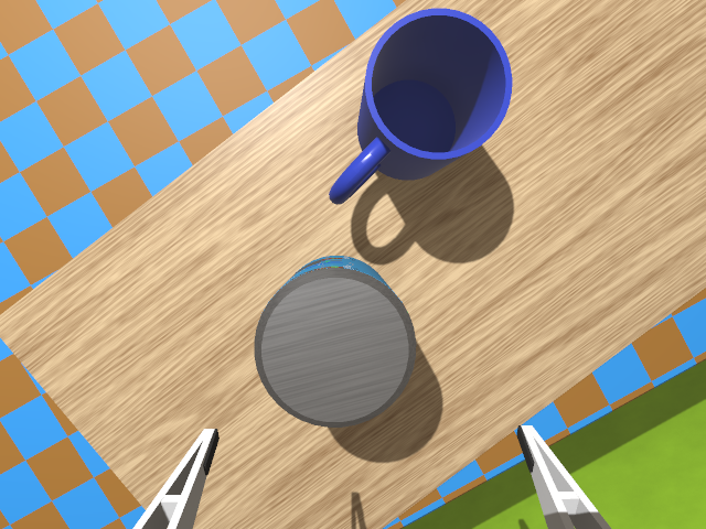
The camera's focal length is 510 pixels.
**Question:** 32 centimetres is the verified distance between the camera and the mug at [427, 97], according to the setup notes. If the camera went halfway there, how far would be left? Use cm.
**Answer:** 16 centimetres.

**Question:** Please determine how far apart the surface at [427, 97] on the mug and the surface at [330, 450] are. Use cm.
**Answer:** About 23.8 centimetres.

